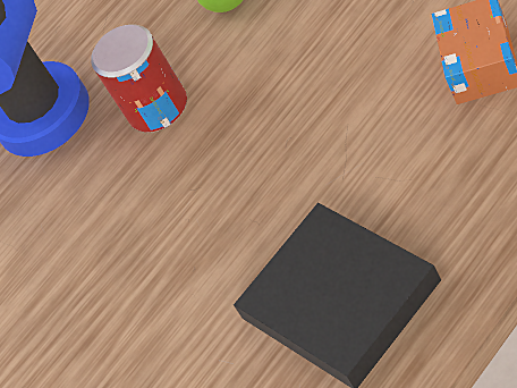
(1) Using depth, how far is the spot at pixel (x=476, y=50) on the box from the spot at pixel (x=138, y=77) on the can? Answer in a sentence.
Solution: The distance from the spot at pixel (x=476, y=50) on the box to the spot at pixel (x=138, y=77) on the can is 0.36 m.
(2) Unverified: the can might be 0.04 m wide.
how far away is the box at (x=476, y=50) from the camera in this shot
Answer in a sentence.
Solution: The box at (x=476, y=50) has a depth from the camera of 1.68 m.
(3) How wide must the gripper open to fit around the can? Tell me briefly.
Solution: In reality, the can is 0.07 m wide.
